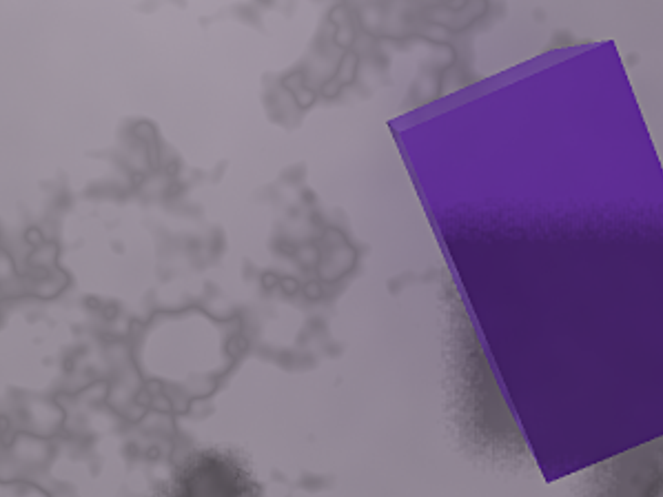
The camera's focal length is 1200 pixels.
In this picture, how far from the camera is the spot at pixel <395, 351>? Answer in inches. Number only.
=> 10.5
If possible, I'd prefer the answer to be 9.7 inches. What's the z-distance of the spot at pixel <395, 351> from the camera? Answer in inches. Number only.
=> 10.5
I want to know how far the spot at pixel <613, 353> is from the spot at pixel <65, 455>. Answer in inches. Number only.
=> 5.1
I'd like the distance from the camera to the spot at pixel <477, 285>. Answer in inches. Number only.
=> 8
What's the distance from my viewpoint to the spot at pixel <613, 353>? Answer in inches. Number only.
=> 8.1
